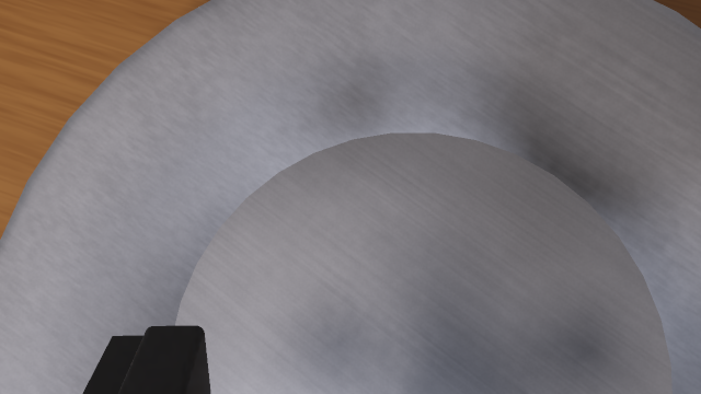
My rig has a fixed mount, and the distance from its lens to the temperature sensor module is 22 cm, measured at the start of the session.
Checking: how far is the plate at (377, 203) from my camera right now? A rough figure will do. 19 cm
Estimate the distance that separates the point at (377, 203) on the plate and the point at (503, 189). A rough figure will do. 4 cm
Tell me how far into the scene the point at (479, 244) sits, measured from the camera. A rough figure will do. 19 cm
